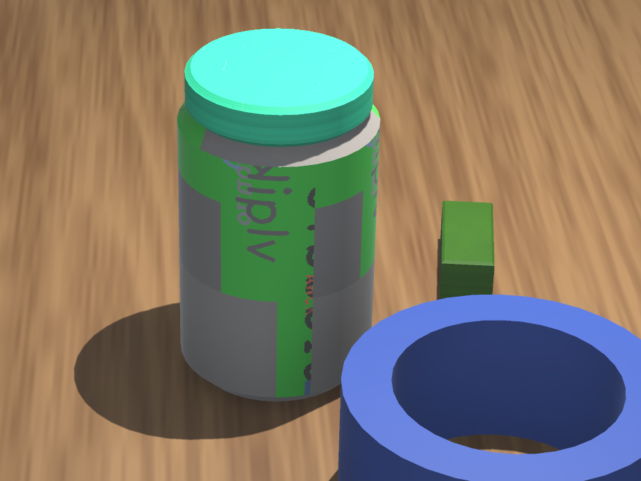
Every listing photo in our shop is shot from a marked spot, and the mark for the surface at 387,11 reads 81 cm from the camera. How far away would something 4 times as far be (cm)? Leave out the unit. 324
